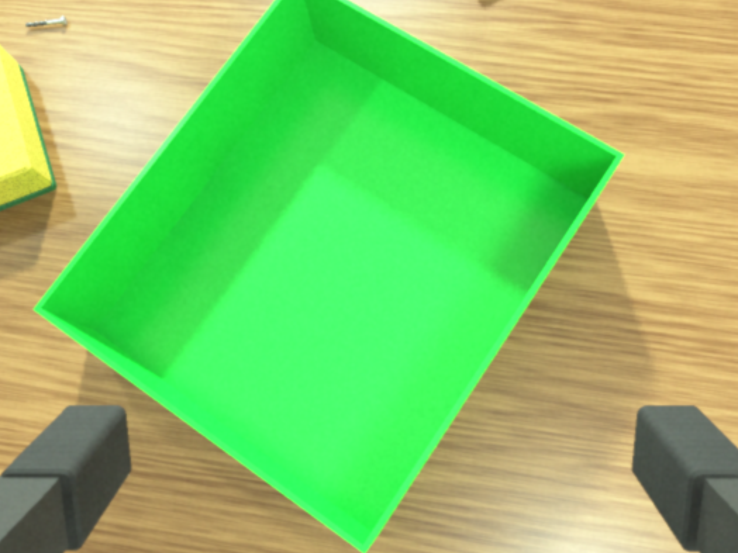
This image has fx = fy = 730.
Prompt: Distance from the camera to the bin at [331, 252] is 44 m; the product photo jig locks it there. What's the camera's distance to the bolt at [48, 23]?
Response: 49 centimeters

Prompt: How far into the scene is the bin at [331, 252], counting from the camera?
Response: About 44 centimeters, going by the photo. Is 44 m a typo?

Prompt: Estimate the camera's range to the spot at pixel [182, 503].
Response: 41 centimeters

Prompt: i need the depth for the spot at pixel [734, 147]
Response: 43 centimeters

